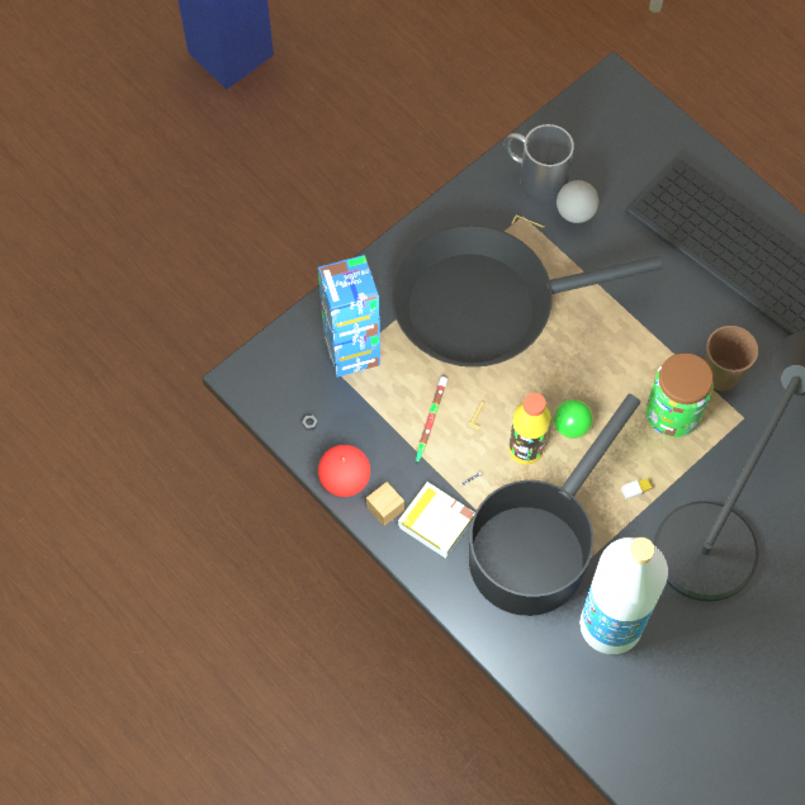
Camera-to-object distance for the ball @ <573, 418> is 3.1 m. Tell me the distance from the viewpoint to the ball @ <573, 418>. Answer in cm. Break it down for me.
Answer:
Depth = 310.0 cm (from the question)
So the depth is 310.0 cm.
